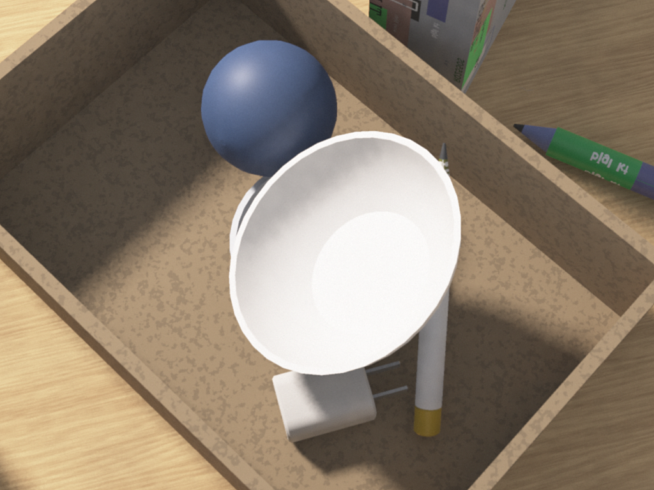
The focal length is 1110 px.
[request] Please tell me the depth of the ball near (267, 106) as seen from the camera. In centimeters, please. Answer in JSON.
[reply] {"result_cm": 51.3}
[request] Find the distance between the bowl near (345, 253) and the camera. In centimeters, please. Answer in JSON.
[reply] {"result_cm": 52.2}
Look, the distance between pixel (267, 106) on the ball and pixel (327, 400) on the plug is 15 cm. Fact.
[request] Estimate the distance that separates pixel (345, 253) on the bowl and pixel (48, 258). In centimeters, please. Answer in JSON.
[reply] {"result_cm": 17}
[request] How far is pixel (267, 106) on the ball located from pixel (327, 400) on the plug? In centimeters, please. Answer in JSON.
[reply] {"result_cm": 15}
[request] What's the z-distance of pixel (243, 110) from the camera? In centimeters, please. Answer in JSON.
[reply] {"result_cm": 55.1}
